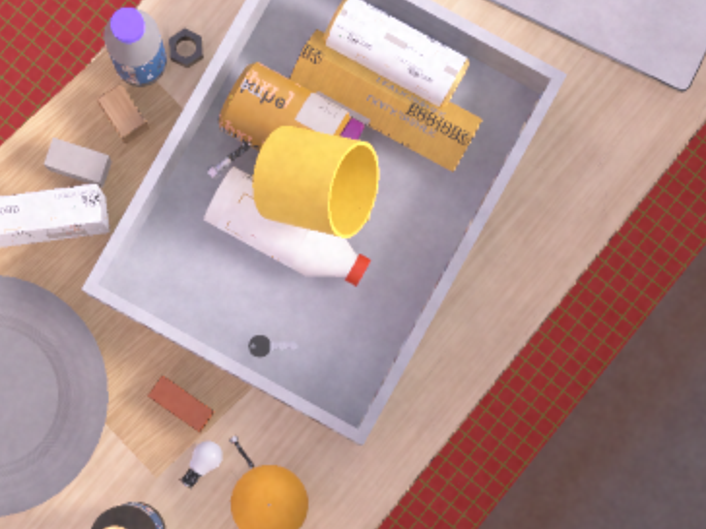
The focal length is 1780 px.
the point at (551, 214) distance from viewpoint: 1.75m
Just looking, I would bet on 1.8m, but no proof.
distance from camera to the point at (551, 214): 1.75m
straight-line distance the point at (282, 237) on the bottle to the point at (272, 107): 0.12m
